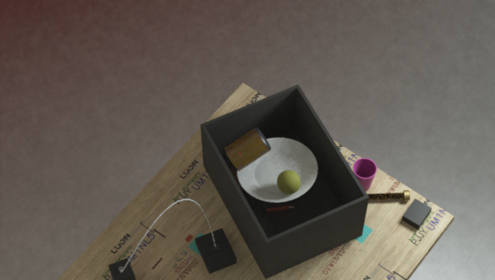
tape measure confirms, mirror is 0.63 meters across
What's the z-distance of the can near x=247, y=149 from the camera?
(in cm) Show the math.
Actual size ≈ 7.2 cm
Edges: (239, 138), (254, 160)
Size in pixels = √((254 − 239)² + (160 − 138)²) = 27 px
Focal length ≈ 1110 px
Depth = focal length × actual size ÷ size in pixels = 1110 × 7.2 ÷ 27 = 296.0 cm
